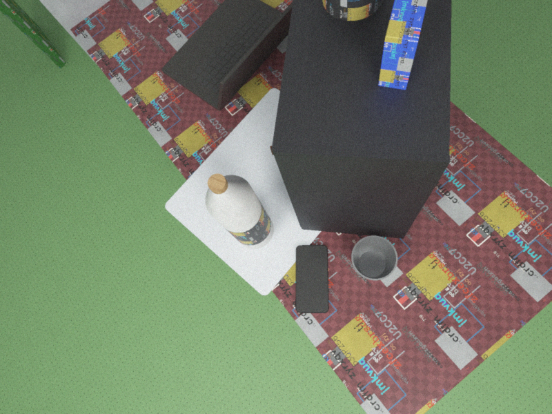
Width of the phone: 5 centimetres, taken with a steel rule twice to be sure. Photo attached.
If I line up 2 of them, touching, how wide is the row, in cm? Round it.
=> That comes to 10 centimetres.
